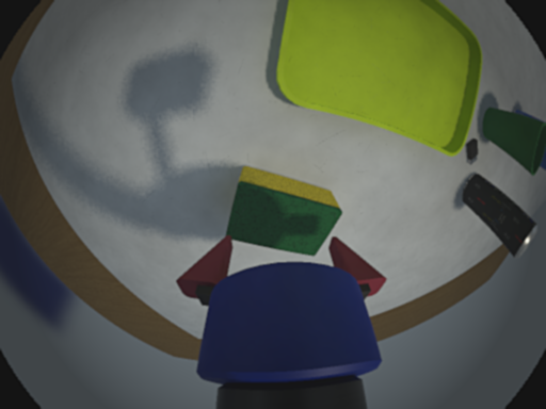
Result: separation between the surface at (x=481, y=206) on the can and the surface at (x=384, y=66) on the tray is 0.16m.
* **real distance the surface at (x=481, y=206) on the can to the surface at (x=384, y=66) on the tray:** 0.16m
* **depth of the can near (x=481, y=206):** 0.106m
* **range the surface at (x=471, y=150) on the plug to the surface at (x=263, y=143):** 0.188m
